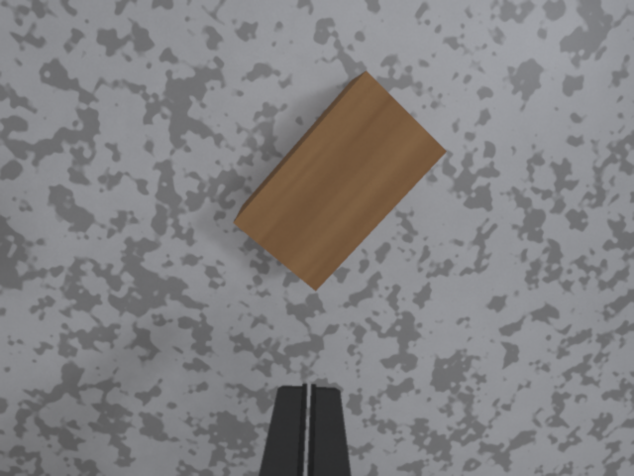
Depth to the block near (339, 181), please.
154 mm

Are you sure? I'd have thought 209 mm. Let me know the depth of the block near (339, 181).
154 mm

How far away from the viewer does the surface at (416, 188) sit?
191 mm

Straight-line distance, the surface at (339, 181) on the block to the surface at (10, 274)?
144 mm

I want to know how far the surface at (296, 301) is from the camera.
200 mm

